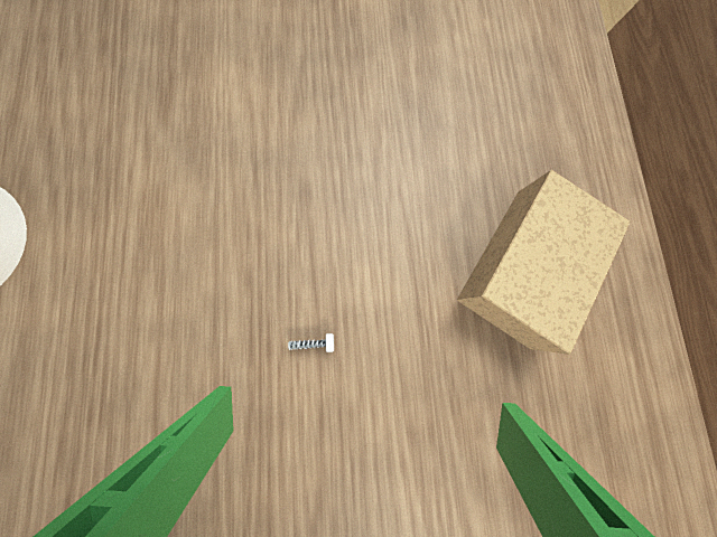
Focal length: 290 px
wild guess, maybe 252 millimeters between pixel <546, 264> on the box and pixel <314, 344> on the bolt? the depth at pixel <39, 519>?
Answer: 164 millimeters
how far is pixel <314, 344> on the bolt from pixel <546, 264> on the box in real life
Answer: 157 millimeters
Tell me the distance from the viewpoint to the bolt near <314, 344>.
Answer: 189 millimeters
